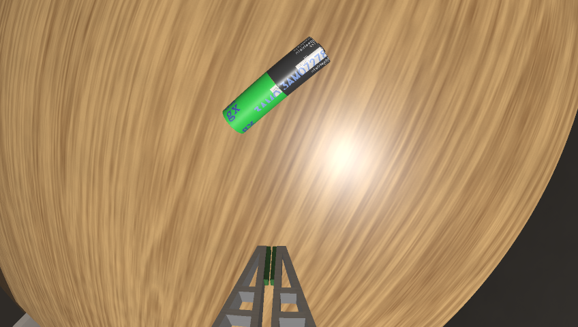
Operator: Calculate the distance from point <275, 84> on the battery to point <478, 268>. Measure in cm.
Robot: about 22.2 centimetres
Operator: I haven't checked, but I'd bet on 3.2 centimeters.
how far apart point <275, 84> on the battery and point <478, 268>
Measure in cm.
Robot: about 22.2 centimetres
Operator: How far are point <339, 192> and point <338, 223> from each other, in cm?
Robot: about 2.3 centimetres
